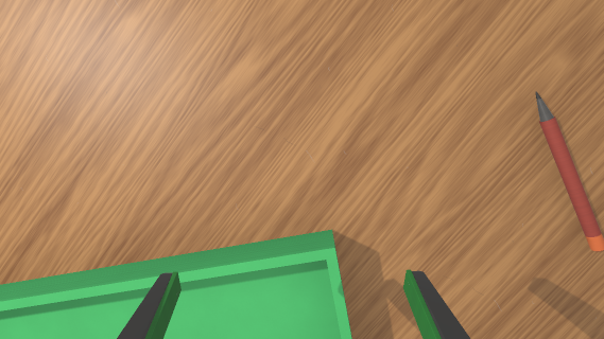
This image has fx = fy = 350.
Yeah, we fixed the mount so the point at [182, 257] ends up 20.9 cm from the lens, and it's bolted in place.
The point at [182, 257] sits 20.9 cm from the camera.
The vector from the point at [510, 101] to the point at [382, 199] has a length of 8.8 cm.
